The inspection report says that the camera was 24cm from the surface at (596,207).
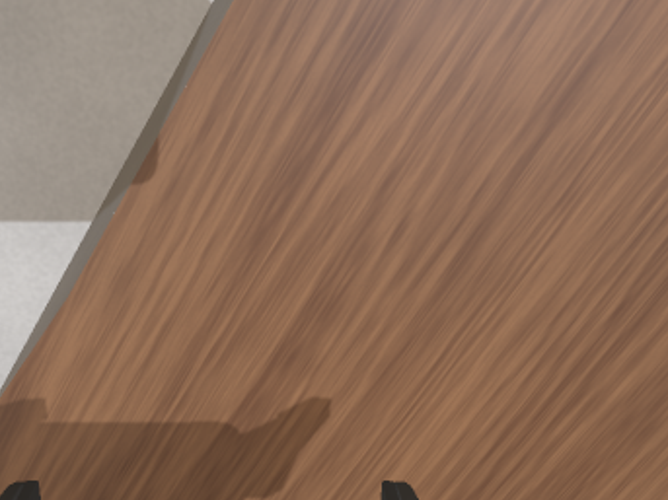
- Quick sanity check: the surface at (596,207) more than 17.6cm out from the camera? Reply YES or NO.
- YES.
